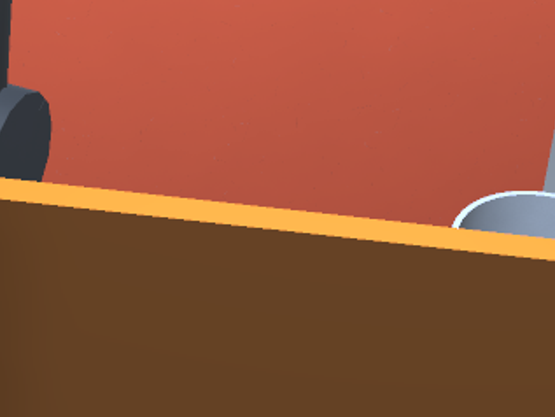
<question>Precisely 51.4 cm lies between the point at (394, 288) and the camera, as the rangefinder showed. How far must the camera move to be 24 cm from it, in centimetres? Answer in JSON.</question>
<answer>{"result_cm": 27.4}</answer>
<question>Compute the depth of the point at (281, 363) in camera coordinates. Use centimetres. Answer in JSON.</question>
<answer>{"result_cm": 53.4}</answer>
